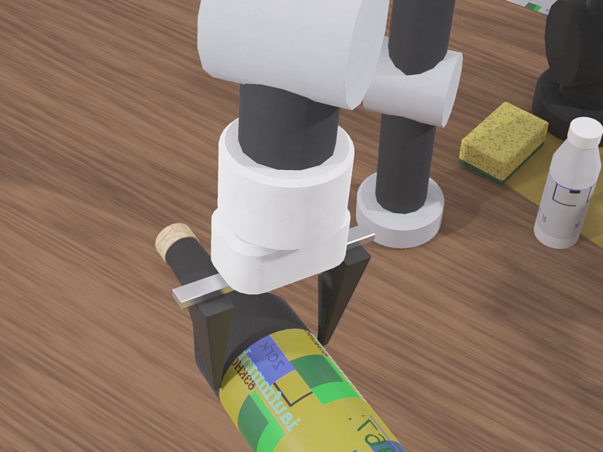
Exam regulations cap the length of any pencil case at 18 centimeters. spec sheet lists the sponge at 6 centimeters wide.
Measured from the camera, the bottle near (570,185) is 84 centimeters away.
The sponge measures 6 centimeters across.
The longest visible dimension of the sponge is 9 centimeters.
